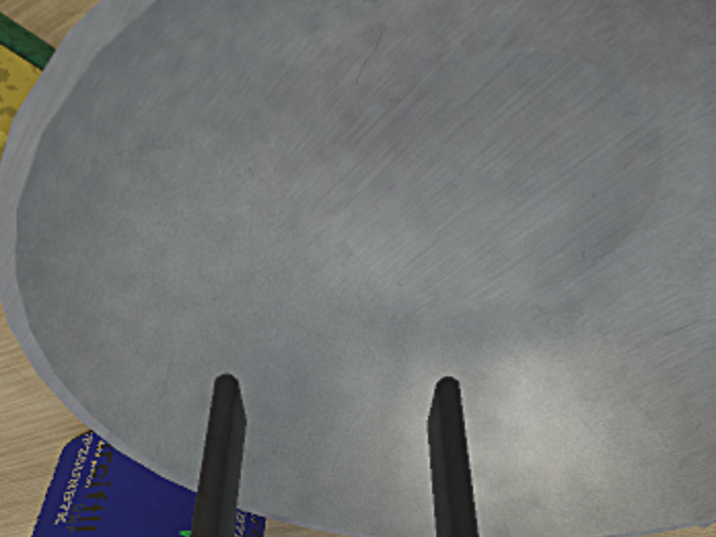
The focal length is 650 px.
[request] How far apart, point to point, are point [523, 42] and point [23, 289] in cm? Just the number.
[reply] 8.4
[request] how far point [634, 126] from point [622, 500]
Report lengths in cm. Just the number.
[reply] 8.8
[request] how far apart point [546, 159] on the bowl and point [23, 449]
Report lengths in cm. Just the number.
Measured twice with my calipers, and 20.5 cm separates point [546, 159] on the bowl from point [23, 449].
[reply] 20.5
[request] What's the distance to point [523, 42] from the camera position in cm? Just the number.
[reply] 10.3
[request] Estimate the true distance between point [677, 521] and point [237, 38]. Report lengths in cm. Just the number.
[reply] 13.5
